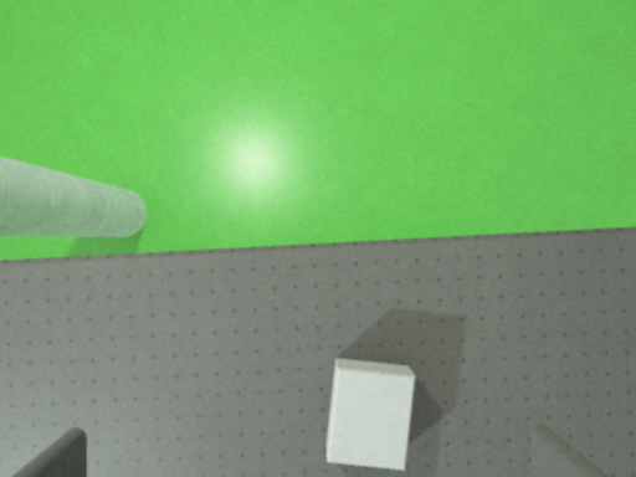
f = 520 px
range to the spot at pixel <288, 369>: 21.8 cm.
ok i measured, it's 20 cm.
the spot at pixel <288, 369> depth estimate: 20 cm.
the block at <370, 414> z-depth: 18.4 cm.
